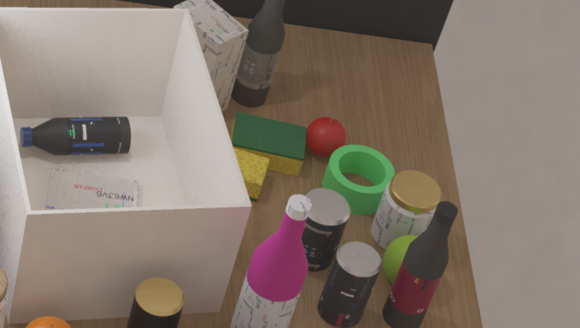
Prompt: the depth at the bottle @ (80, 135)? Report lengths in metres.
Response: About 2.5 meters

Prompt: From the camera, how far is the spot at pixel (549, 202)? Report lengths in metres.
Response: About 3.7 meters

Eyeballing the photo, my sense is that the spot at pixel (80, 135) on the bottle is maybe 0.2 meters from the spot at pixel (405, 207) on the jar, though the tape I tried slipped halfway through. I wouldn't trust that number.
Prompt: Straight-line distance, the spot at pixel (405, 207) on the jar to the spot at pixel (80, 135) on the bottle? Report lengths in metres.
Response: About 0.5 meters

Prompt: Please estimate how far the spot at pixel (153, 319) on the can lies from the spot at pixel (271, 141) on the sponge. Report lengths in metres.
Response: About 0.5 meters

